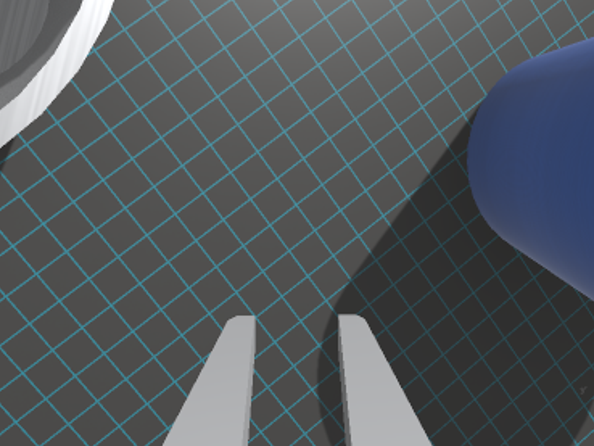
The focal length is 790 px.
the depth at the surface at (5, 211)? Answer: roughly 7 inches
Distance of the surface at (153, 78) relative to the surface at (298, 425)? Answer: roughly 3.7 inches
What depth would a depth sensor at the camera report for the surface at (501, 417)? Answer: roughly 8.6 inches
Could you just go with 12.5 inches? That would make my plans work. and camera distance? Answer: roughly 8.6 inches
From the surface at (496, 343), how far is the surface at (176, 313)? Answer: roughly 3.4 inches
